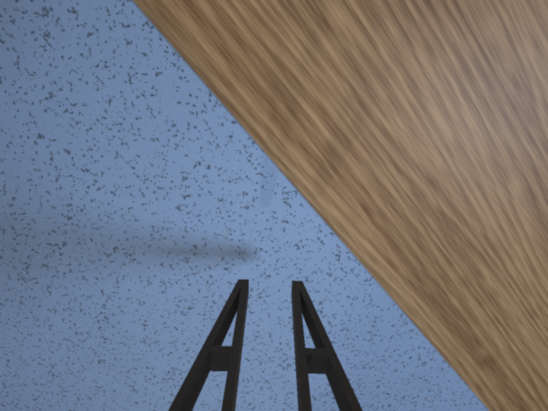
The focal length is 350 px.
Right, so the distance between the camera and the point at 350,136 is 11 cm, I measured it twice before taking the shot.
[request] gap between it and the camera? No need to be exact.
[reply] 11 cm.
